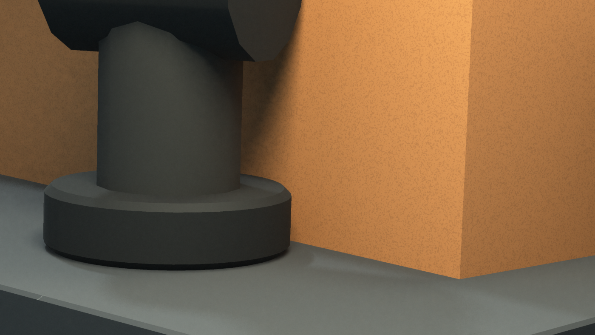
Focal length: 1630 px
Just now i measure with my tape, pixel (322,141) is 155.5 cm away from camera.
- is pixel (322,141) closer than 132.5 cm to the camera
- No.
